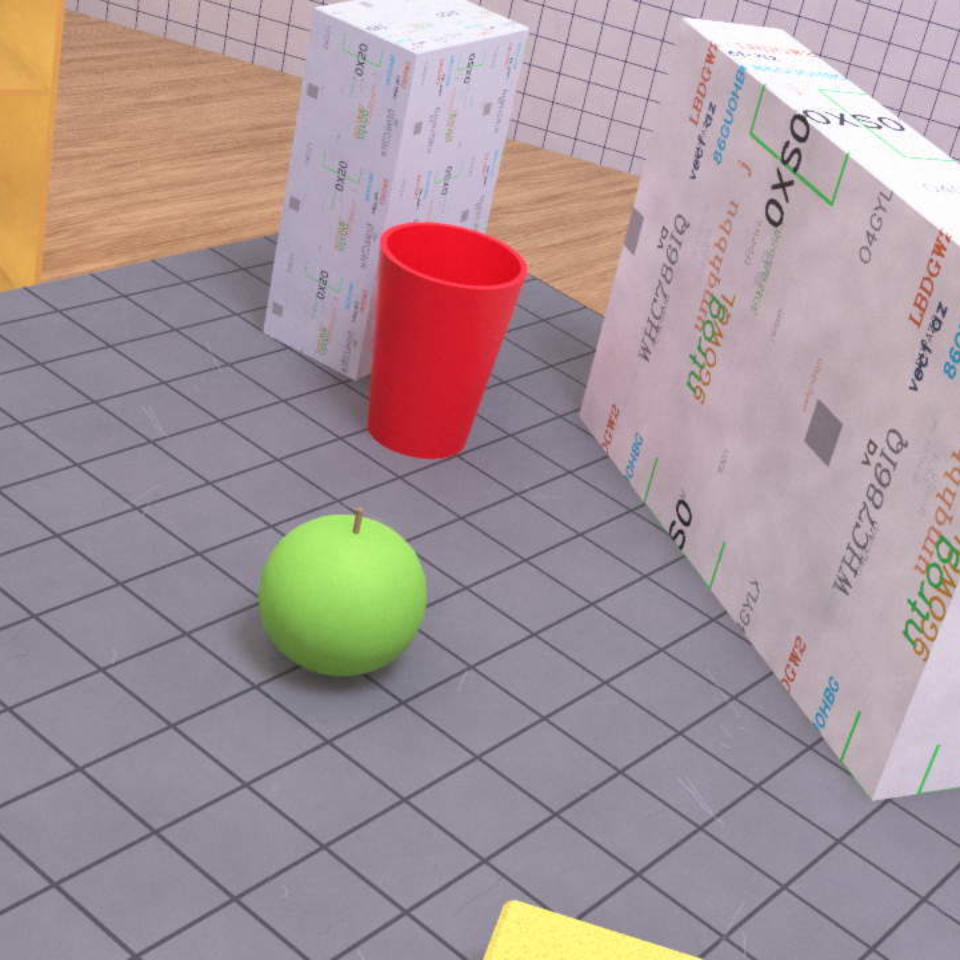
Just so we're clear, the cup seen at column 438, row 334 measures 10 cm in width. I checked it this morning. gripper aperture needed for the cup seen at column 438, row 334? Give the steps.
Actual size ≈ 10.0 cm (given)
No estimate is needed, so the answer is 10.0 cm.
